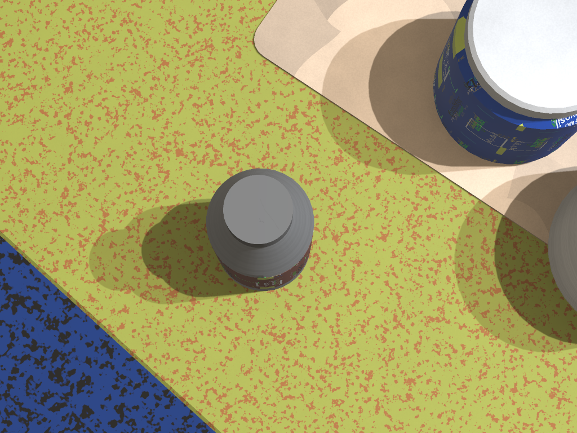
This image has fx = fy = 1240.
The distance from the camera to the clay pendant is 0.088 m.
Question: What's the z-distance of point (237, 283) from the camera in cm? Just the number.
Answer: 64.6

